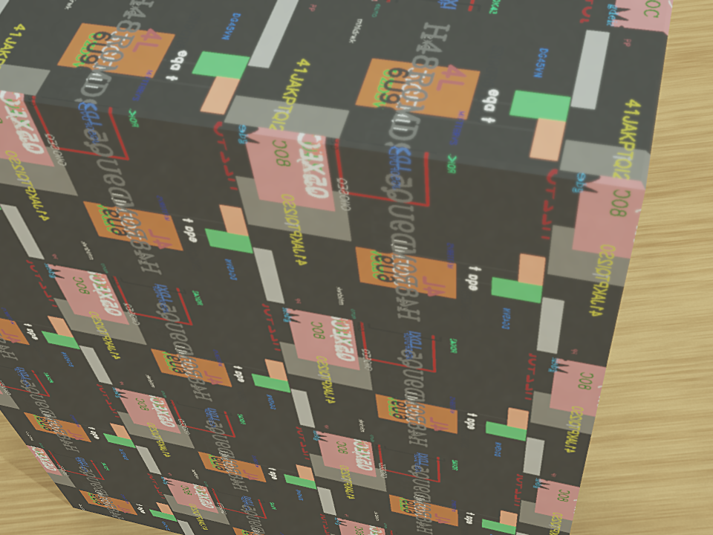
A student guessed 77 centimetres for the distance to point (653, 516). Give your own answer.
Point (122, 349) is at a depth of 24 centimetres.
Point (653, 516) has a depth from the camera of 33 centimetres.
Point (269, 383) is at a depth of 23 centimetres.
